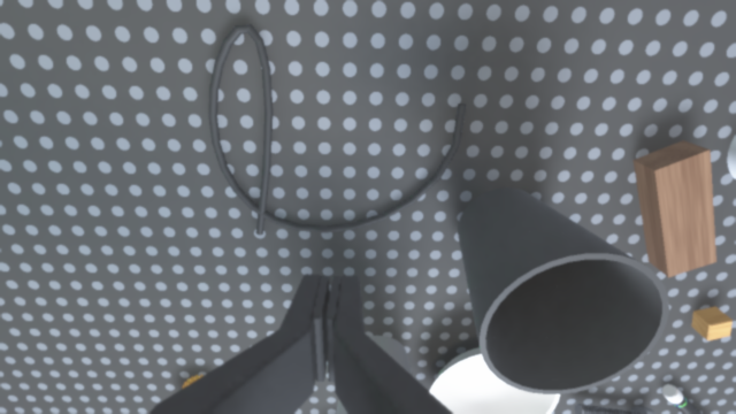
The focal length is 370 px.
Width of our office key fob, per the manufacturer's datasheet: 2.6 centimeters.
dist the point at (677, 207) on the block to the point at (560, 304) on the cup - 10.3 centimeters
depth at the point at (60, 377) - 33.8 centimeters
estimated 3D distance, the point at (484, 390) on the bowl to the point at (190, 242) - 28.8 centimeters
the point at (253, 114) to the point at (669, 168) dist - 26.5 centimeters
